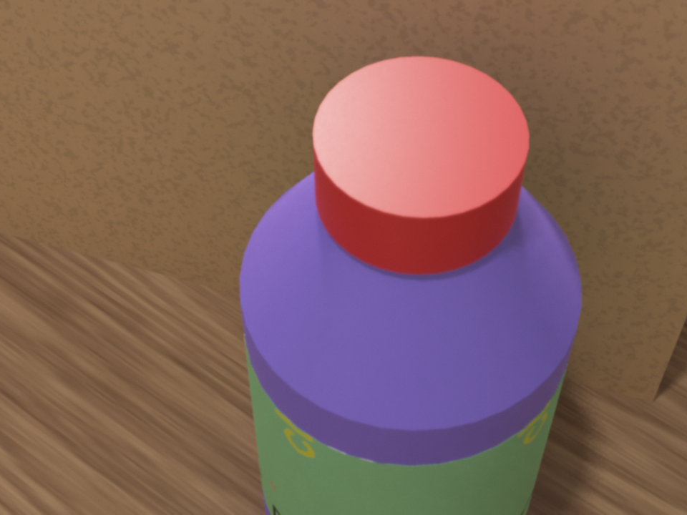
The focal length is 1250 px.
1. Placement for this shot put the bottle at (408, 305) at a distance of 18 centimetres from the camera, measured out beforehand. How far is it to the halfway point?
9 centimetres
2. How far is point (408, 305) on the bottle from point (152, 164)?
10.6 centimetres
